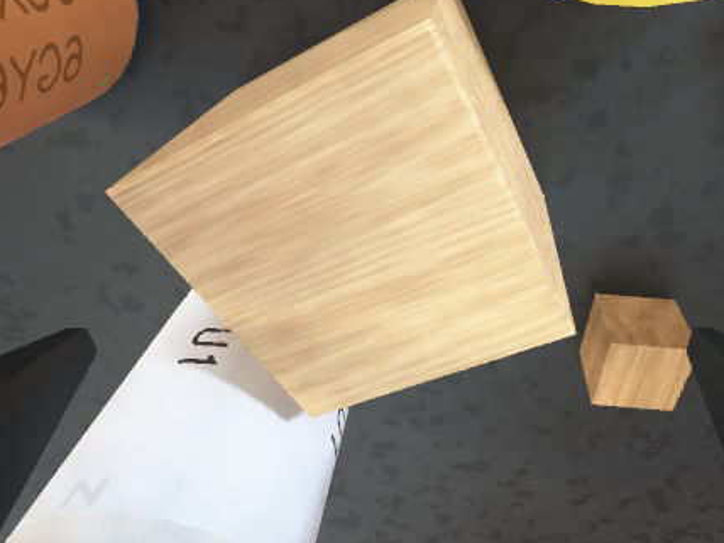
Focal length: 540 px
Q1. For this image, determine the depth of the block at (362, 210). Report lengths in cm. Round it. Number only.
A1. 9

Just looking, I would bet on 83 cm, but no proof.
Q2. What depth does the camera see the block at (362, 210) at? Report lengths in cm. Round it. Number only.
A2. 9

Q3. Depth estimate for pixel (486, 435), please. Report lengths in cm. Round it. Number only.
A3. 21

